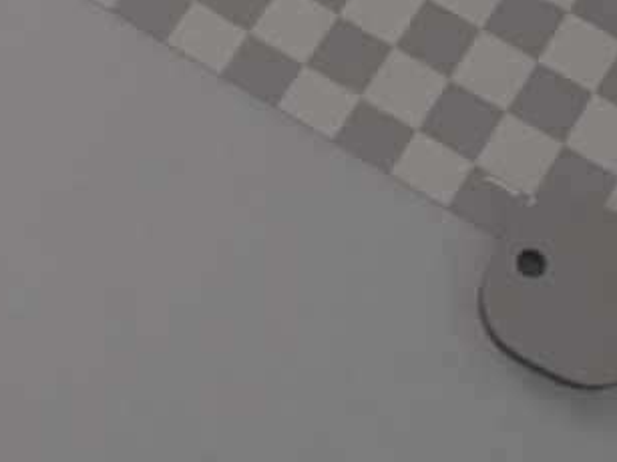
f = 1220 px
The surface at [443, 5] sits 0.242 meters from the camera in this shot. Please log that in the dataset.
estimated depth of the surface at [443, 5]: 0.242 meters
